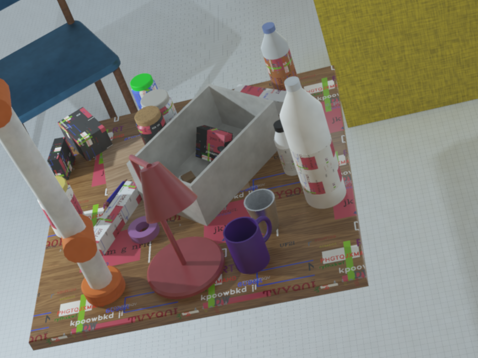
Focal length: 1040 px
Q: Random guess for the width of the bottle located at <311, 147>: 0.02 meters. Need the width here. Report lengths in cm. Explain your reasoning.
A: Distance ≈ 210.8 cm
Edge pixels: (290, 148), (330, 135)
Size in the image = √((330 - 290)² + (148 - 135)²) = 42 px
Physical size = distance × size in the image / focal length = 210.8 × 42 / 1040 = 8.5 cm
